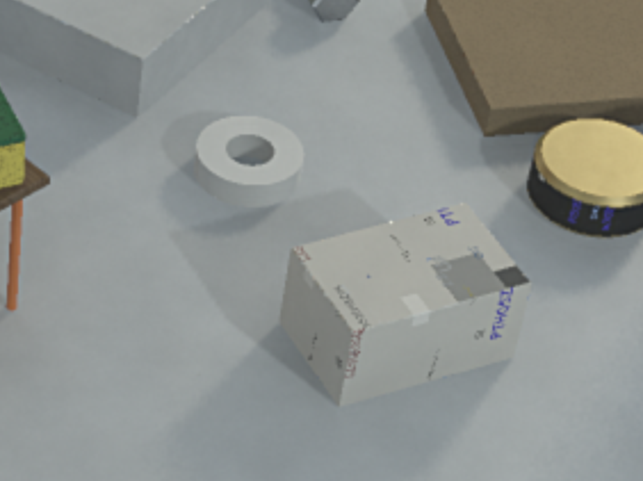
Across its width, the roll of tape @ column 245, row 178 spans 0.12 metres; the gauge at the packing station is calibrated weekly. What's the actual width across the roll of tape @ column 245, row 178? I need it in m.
0.12 metres.

